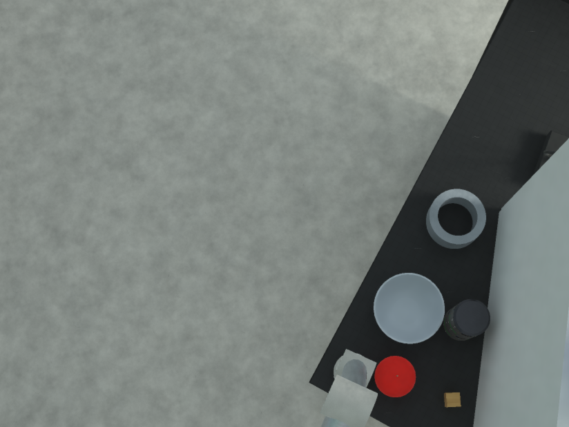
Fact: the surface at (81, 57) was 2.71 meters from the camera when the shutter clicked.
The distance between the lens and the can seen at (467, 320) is 1.43 meters.
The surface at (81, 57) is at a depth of 2.71 meters.
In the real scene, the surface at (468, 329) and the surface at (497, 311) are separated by 0.08 meters, point to point.
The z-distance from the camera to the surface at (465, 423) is 1.51 meters.
